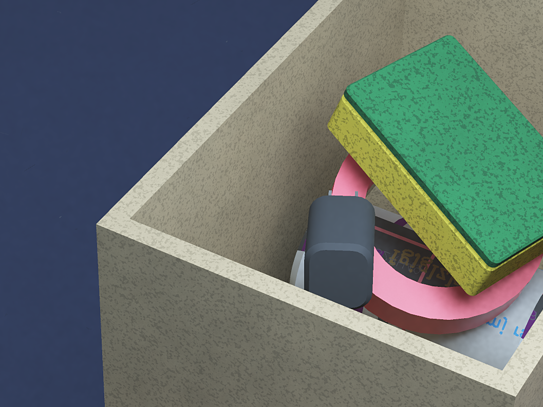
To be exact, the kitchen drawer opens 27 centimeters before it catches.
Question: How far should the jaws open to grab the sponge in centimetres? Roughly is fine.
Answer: 8 centimeters.

